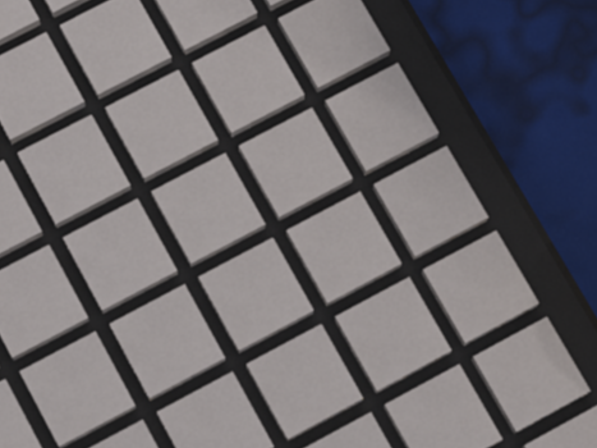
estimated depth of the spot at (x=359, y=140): 39.9 cm
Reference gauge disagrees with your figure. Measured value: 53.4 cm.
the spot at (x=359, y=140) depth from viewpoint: 53.4 cm
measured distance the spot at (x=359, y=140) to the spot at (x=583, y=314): 7.2 cm
